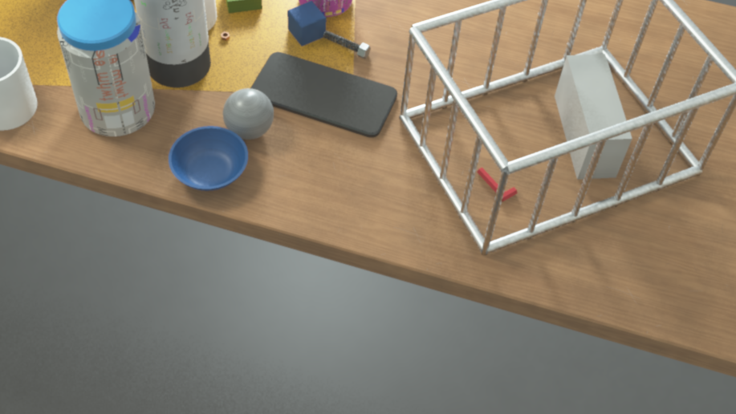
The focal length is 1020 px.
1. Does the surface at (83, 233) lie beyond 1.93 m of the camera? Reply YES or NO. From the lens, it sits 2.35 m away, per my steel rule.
YES
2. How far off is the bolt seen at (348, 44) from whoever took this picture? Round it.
1.6 m from the camera.
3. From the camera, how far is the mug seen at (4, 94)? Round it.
Depth: 1.43 m.
